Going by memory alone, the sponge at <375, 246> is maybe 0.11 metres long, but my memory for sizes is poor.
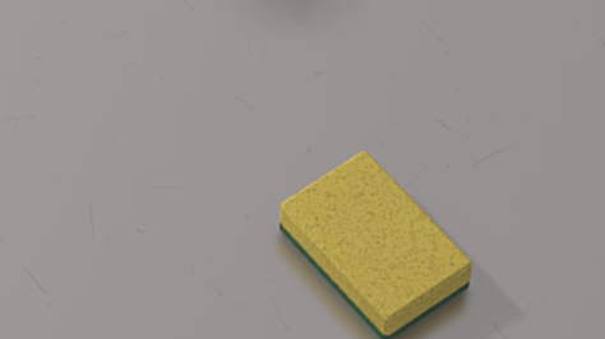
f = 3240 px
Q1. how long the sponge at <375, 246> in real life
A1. 0.1 metres

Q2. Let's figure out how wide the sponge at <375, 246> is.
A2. 0.06 metres

